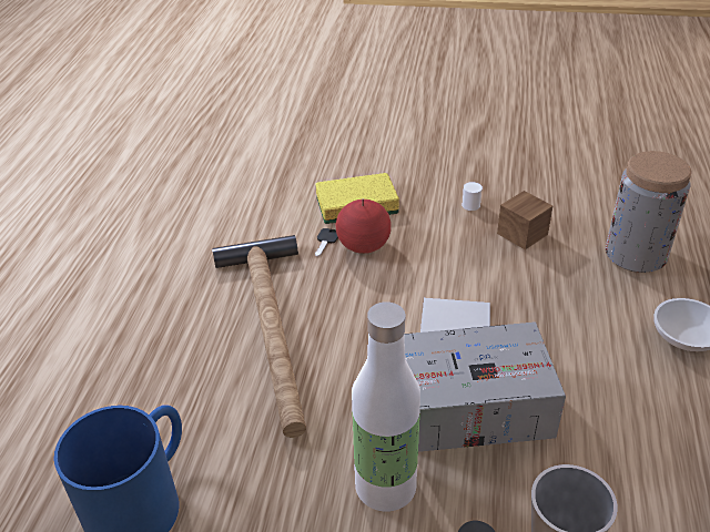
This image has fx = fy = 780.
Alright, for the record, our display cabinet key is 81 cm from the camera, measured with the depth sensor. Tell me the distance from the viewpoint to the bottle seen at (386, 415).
Looks like 65.6 cm.
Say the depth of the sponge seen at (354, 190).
Close to 111.3 cm.
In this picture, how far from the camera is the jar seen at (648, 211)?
Maybe 93.6 cm.
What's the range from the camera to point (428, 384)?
77.9 cm or so.
